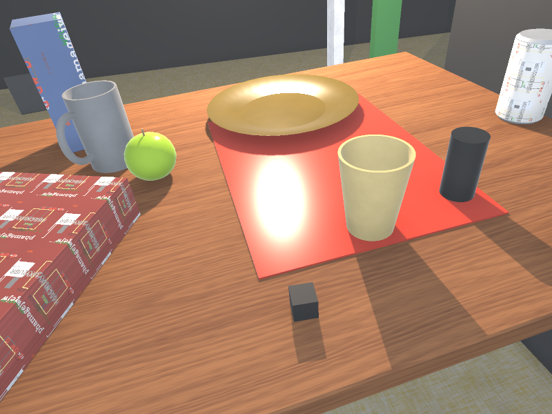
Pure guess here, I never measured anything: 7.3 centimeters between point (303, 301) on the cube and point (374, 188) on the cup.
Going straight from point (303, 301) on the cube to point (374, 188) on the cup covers 12.3 centimeters.
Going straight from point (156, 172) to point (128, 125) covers 10.7 centimeters.
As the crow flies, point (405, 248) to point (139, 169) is 34.7 centimeters.
